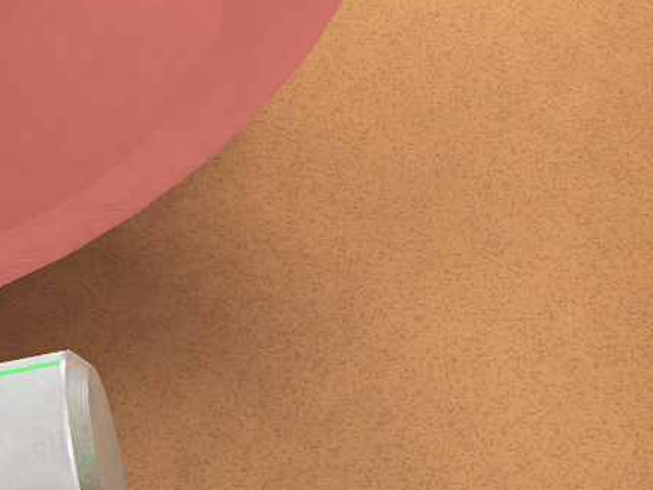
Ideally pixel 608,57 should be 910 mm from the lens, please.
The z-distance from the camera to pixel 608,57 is 1002 mm.
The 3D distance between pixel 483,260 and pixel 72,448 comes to 211 mm.
